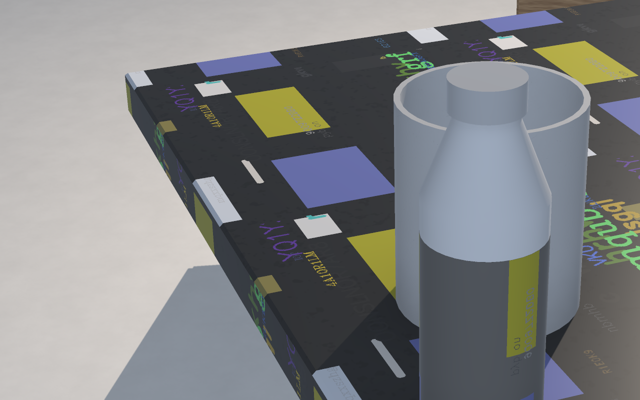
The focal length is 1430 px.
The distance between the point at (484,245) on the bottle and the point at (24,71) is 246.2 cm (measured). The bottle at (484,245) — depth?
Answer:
52.7 cm from the camera.
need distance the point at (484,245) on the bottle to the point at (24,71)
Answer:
It comes to 246.2 cm.
